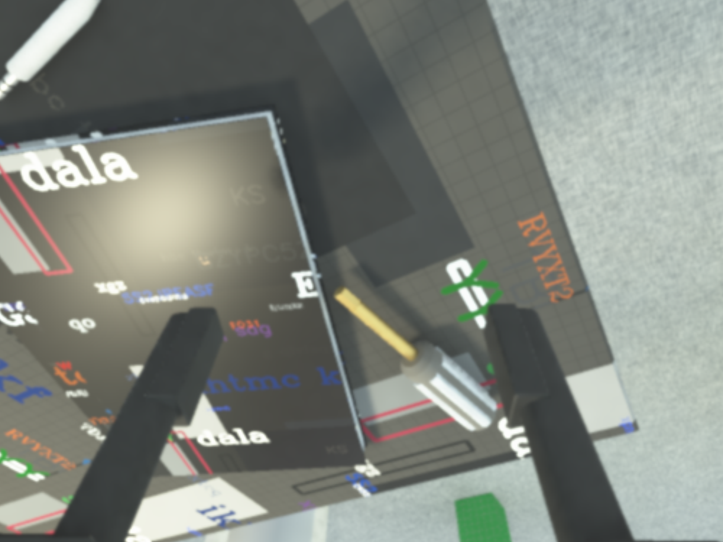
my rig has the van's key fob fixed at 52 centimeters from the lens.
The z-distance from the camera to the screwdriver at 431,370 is 20 centimeters.
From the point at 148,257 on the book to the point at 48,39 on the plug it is 8 centimeters.
